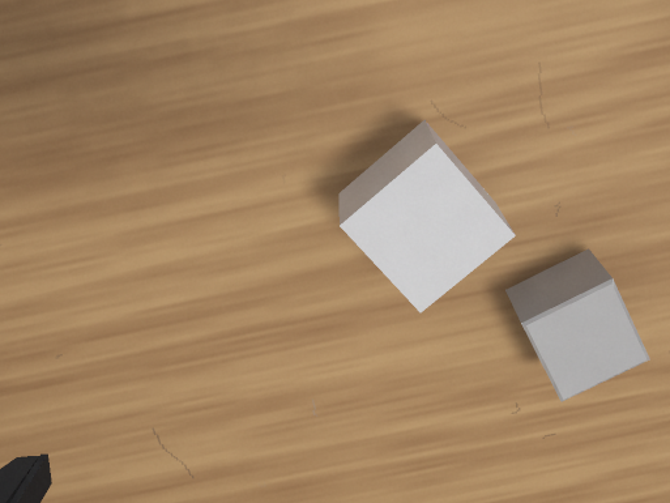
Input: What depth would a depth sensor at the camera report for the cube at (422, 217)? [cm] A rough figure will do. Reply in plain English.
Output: 29 cm, roughly.
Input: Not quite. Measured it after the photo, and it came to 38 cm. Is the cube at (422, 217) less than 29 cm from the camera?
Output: no
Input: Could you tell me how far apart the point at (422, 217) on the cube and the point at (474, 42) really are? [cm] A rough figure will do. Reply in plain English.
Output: 9 cm
